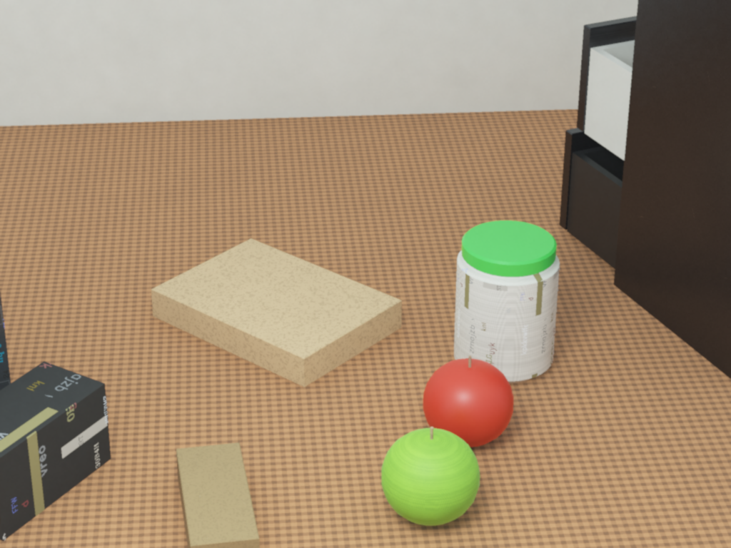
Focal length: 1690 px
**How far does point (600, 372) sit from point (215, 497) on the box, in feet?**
1.3 feet

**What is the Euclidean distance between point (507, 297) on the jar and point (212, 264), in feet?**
1.1 feet

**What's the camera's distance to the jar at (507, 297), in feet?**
4.7 feet

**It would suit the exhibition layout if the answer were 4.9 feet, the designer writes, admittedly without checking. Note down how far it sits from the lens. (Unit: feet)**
4.7 feet

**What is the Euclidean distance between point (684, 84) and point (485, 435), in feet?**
1.2 feet

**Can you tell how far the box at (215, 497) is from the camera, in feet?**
4.2 feet

